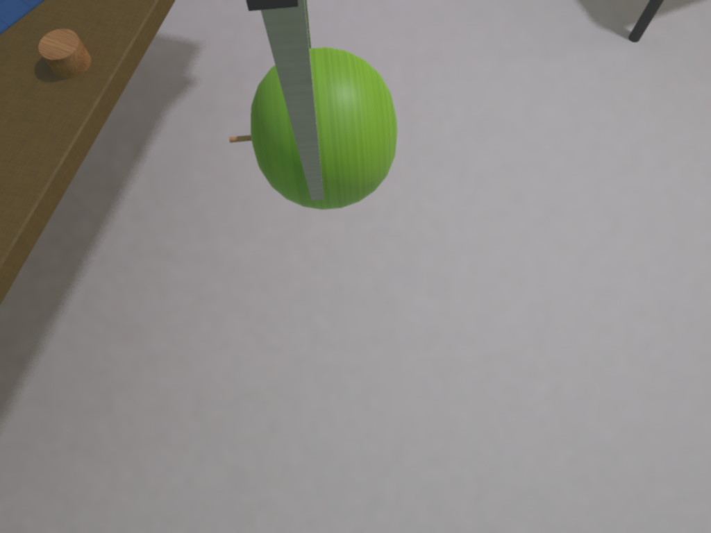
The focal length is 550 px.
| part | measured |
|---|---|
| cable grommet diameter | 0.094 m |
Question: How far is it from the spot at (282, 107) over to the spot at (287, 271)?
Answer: 0.955 m

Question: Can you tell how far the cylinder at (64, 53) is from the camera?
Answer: 0.561 m

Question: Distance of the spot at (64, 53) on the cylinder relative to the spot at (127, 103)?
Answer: 0.826 m

